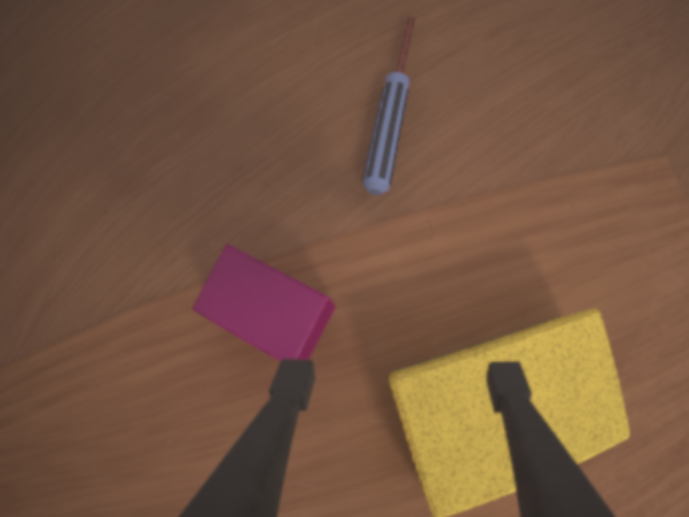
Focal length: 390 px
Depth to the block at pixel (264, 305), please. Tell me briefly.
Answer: Along the camera's viewing axis, the block at pixel (264, 305) is 6 inches out.
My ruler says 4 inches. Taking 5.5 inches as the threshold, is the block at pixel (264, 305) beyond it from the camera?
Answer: no
